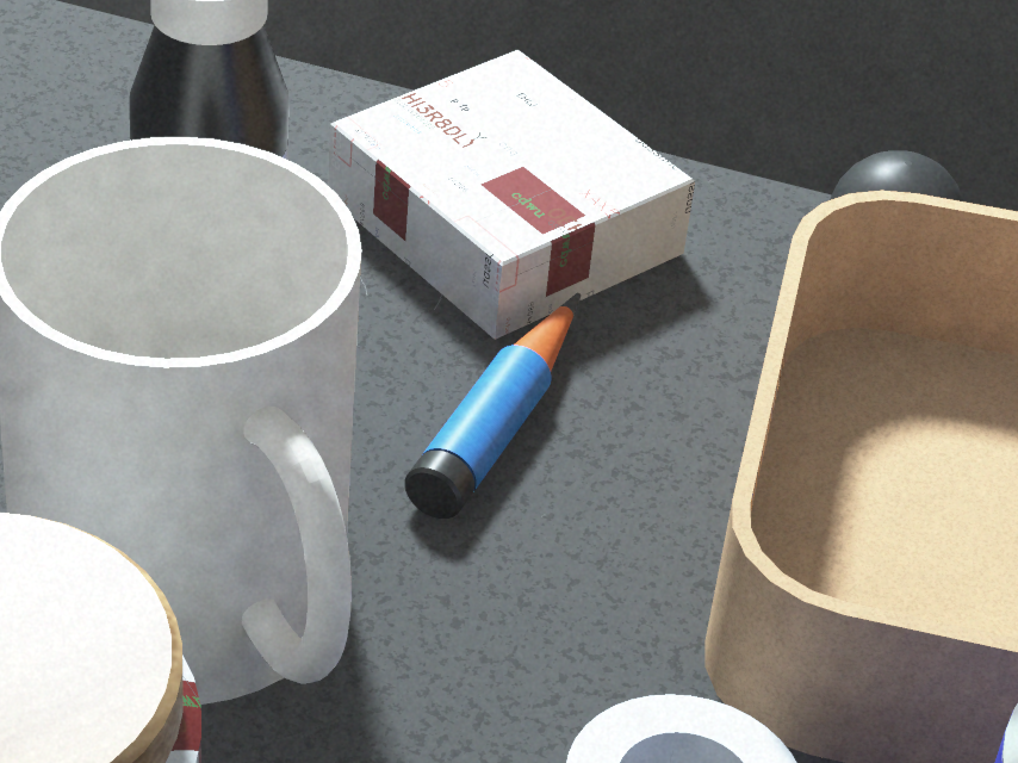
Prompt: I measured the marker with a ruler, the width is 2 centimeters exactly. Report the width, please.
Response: You said it's 2 centimeters.

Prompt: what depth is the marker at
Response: 81.1 centimeters.

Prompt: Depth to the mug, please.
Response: The camera is 66.8 centimeters from the mug.

